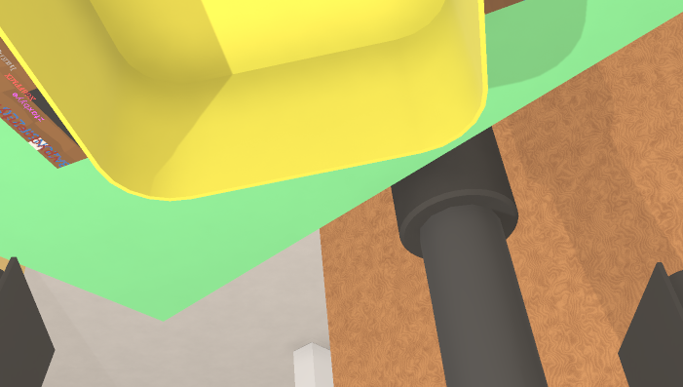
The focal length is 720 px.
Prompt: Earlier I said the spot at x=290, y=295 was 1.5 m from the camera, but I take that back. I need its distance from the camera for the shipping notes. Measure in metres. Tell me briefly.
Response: That's 2.084 m.

